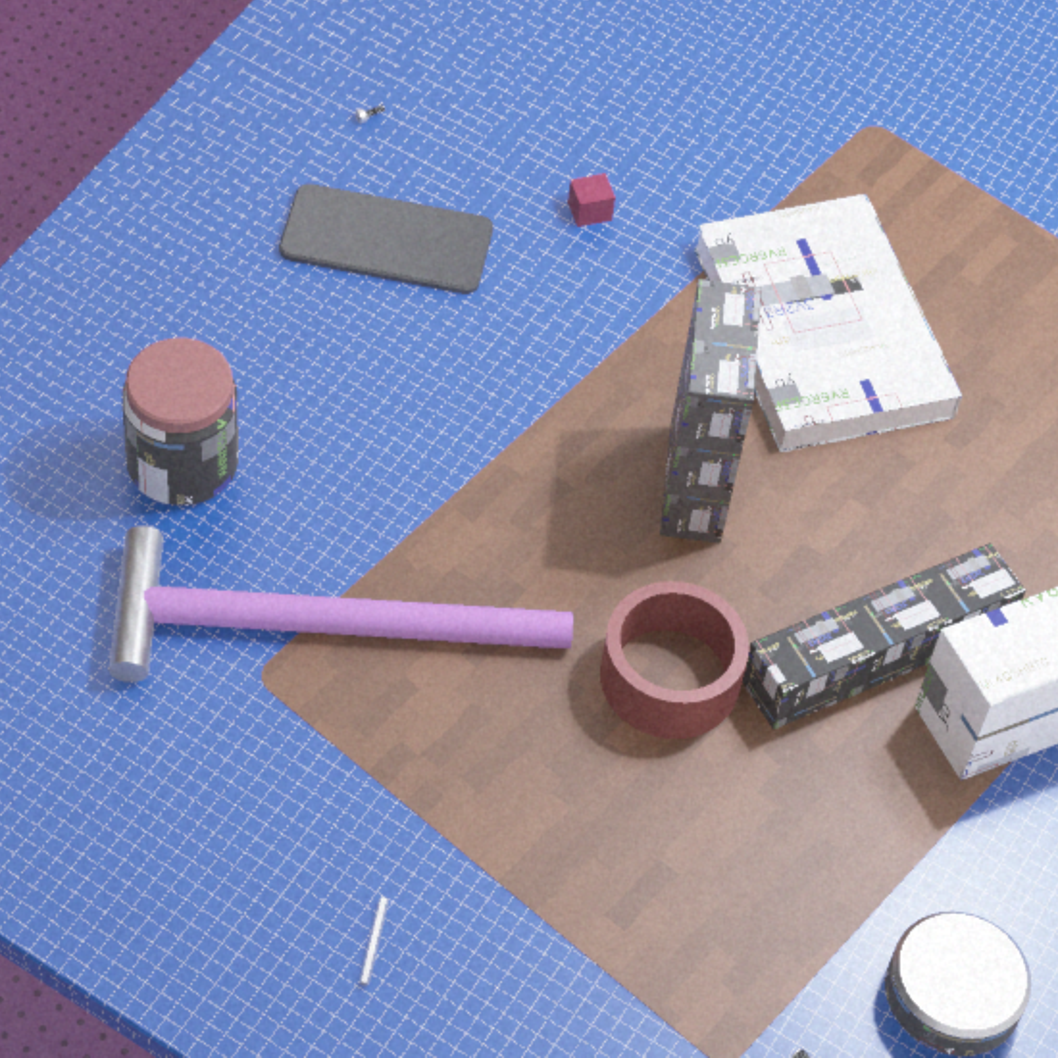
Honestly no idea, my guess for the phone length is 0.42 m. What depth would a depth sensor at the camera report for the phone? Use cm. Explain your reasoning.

Physical span ≈ 15.2 cm
Edges: (288, 219), (484, 257)
Span in pixels = √((484 − 288)² + (257 − 219)²) = 200 px
Focal length ≈ 2860 px
Depth = focal length × physical span / span in pixels = 2860 × 15.2 / 200 = 217.4 cm
